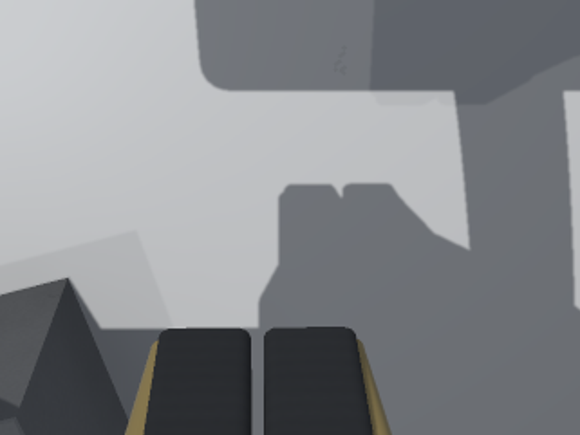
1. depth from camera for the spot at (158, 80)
Around 0.149 m
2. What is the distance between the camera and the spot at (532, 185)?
Around 0.16 m
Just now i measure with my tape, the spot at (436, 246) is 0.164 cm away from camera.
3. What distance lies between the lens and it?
0.164 cm can't be right. It looks like about 0.164 m.
